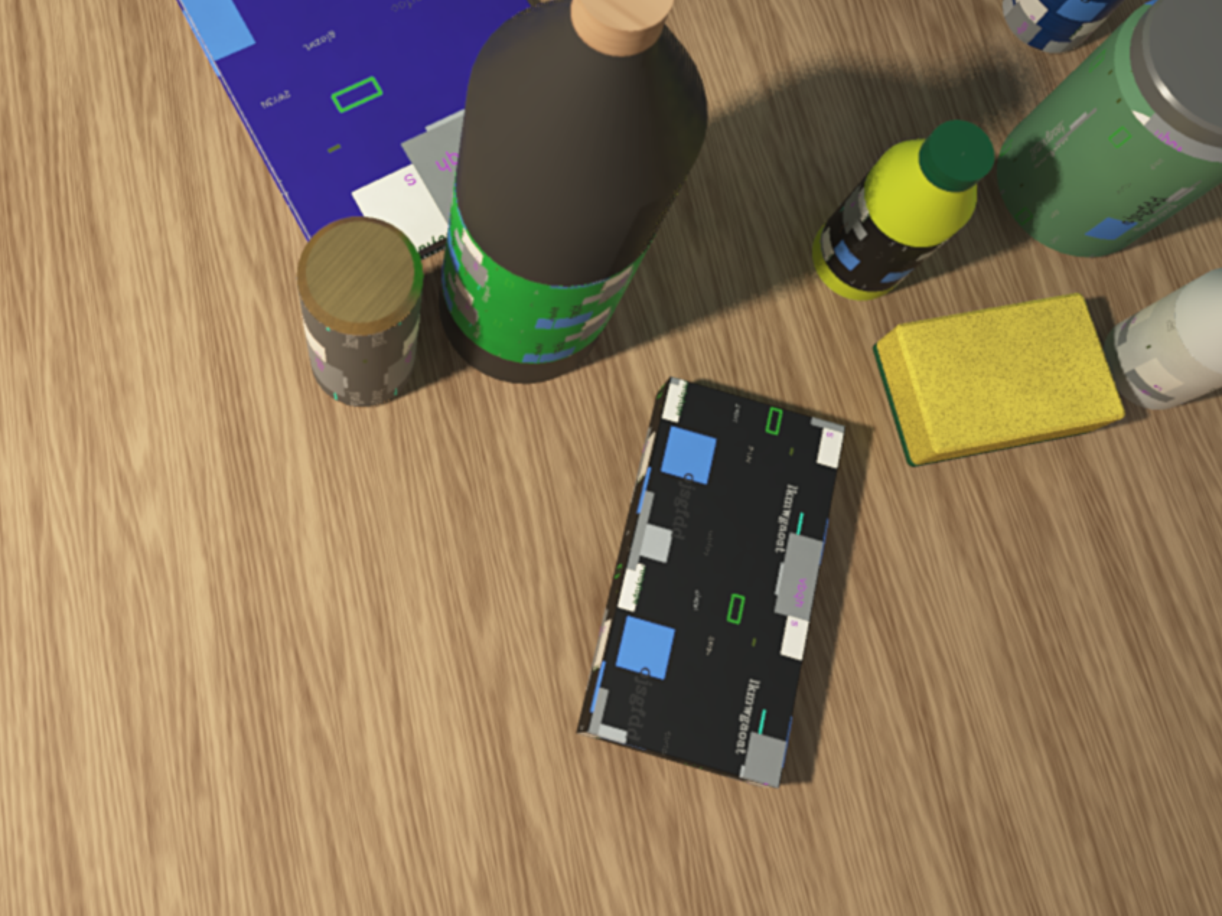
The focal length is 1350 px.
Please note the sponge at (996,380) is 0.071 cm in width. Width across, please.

It looks closer to 0.071 m, so I'd double-check that 0.071 cm.

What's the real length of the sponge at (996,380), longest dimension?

0.109 m

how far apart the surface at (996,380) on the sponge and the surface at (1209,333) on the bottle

0.098 m

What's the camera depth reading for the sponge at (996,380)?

0.672 m

